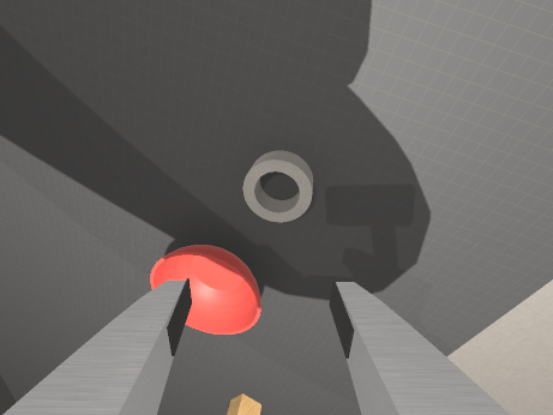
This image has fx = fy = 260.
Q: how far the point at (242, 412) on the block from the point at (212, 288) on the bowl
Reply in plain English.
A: The distance is about 22.4cm.
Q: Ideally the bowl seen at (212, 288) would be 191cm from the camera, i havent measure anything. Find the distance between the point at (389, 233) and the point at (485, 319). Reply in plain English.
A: I'd say 12.1cm.
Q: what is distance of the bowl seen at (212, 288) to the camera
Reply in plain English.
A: 26.9cm, roughly.
